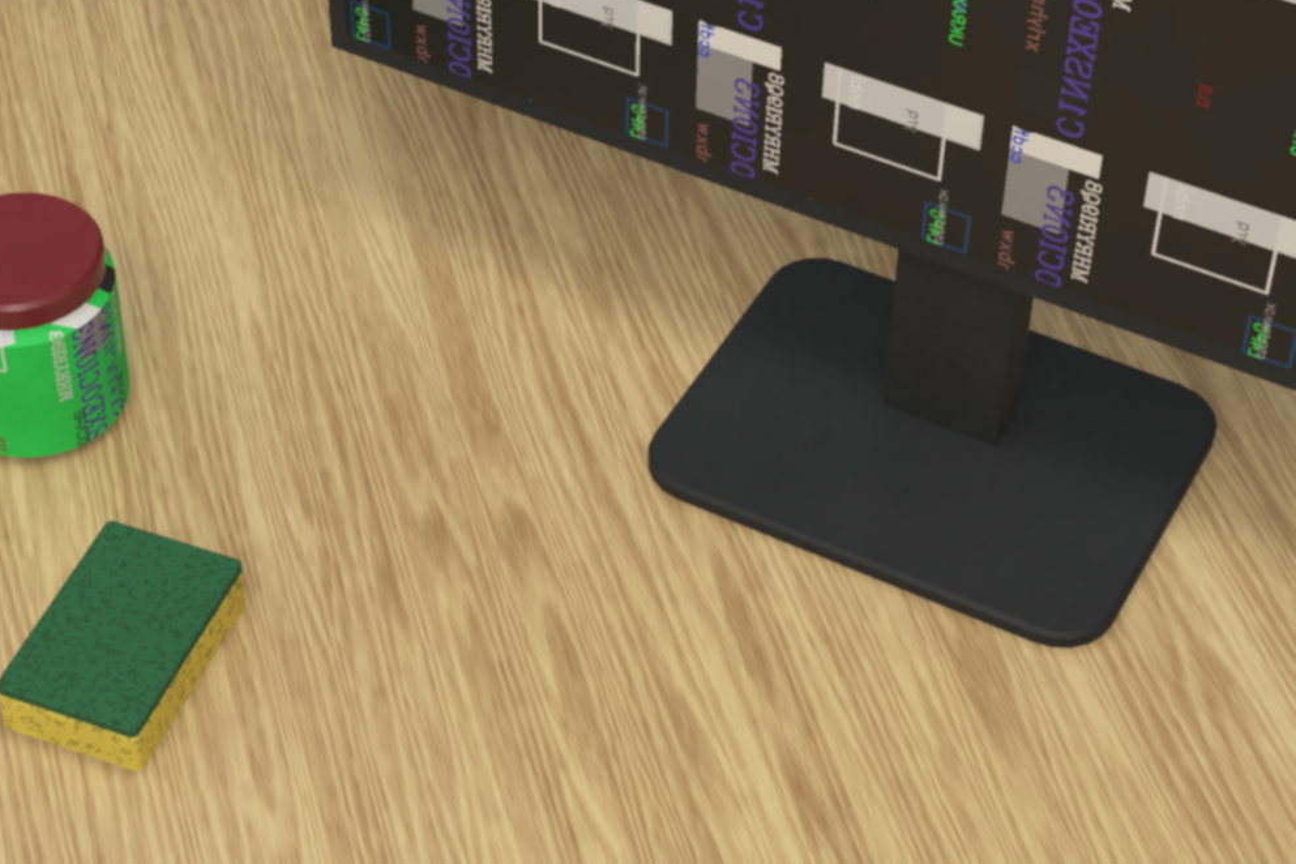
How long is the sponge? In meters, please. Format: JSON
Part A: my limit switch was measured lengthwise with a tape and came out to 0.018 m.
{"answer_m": 0.1}
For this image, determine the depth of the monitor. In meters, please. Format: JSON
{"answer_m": 1.26}
